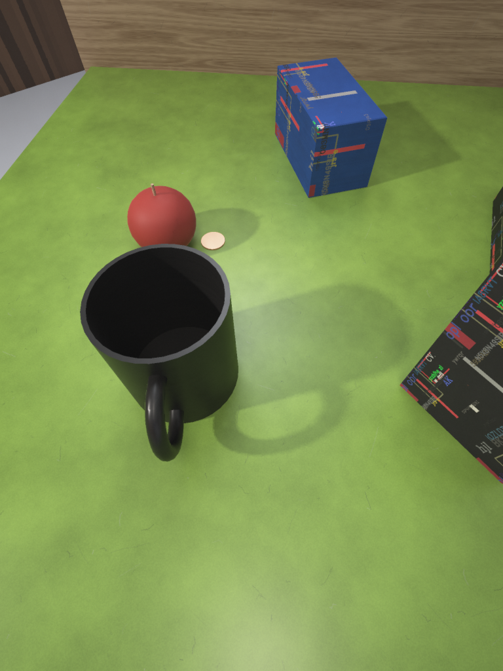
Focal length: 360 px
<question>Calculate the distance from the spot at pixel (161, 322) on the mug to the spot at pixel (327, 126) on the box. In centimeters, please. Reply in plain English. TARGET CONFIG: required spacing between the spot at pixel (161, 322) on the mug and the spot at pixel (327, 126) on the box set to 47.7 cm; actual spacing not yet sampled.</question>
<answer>roughly 22.8 centimeters</answer>
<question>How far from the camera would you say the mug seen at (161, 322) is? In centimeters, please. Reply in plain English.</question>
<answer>About 28.5 centimeters.</answer>
